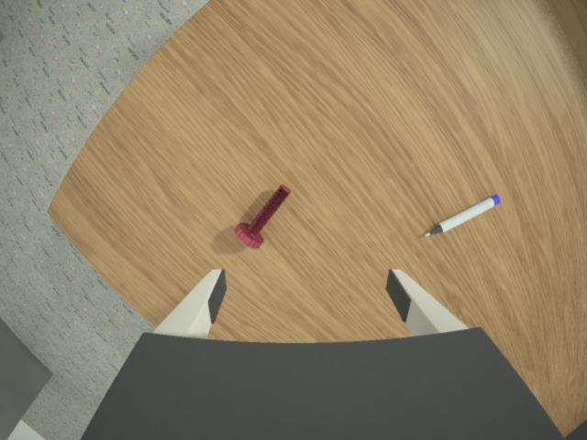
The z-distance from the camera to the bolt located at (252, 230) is 26.3 cm.
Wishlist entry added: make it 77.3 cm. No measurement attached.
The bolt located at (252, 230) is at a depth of 26.3 cm.
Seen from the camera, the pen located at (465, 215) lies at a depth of 26.7 cm.
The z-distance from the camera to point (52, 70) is 73.9 cm.
